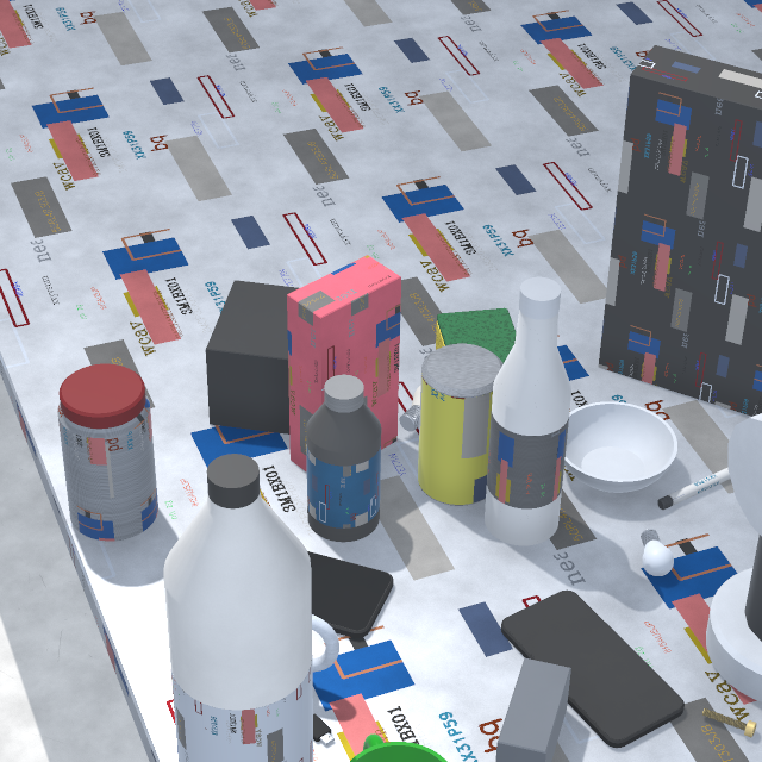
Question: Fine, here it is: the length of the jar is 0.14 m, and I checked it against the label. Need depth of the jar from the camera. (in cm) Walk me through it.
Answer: Actual size = 14.0 cm (given)
Edge pixels: (98, 364), (119, 539)
Apparent size = √((119 − 98)² + (539 − 364)²) = 176 px
Focal length ≈ 1890 px
Distance = focal length × actual size ÷ apparent size = 1890 × 14.0 ÷ 176 = 150.3 cm
